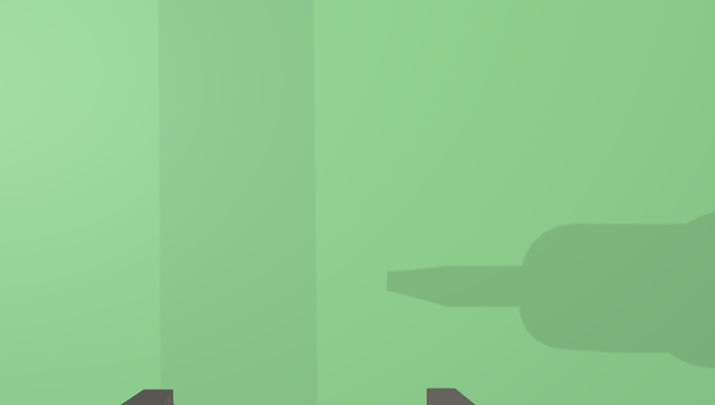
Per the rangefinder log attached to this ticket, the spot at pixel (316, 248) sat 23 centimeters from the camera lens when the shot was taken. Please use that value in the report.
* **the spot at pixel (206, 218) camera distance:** 22.7 centimeters.
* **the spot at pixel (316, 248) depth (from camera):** 23 centimeters.
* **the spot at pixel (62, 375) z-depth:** 23.9 centimeters.
